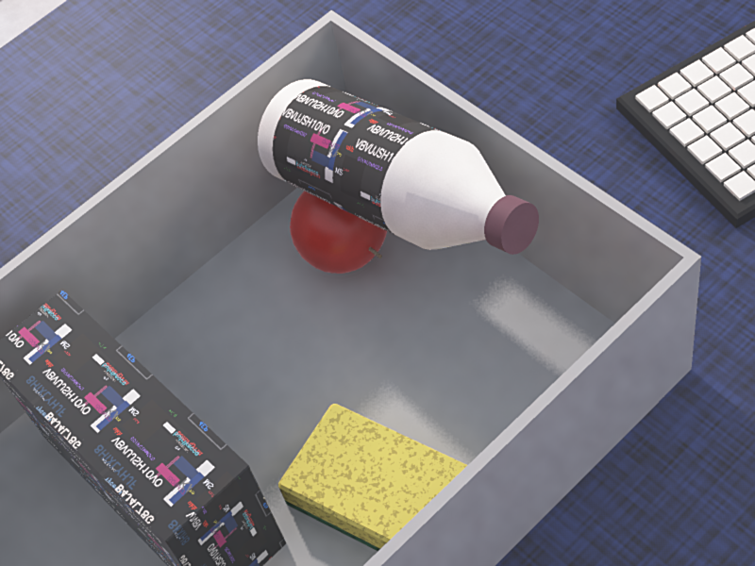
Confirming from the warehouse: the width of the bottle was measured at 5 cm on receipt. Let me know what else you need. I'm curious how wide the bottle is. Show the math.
Physical size = 5.0 cm (given)
No estimate is needed, so the answer is 5.0 cm.
